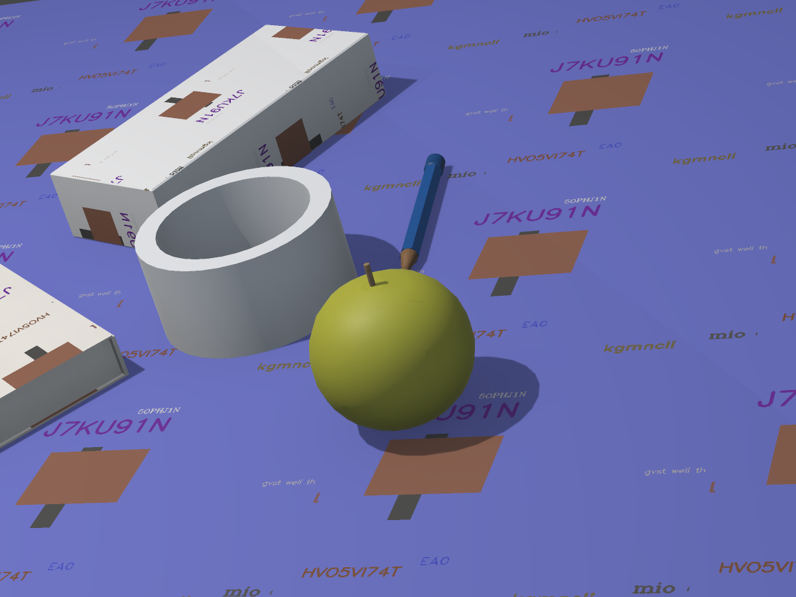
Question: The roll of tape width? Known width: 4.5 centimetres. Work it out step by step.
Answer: Actual size = 4.5 cm, as given
Answer: 4.5 cm
